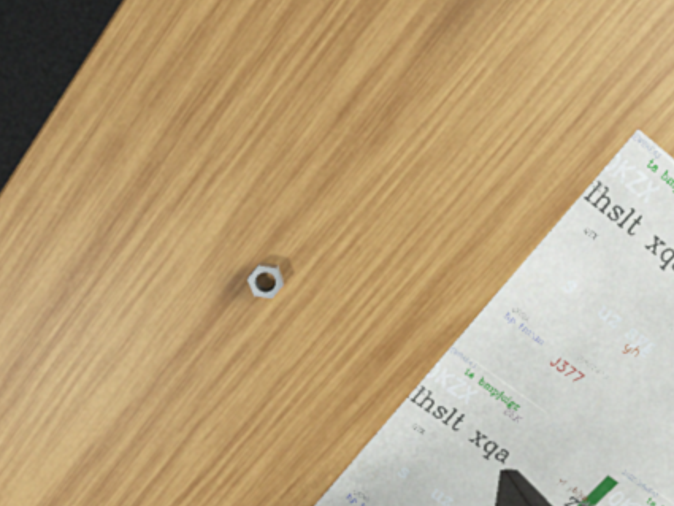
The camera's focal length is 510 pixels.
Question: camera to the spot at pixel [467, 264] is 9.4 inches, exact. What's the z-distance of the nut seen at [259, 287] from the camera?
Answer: About 9.1 inches

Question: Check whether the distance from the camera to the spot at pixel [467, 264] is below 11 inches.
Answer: Yes

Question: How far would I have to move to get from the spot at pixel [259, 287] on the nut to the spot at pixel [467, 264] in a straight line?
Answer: About 3.7 inches

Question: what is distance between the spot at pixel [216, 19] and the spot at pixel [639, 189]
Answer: About 7.7 inches

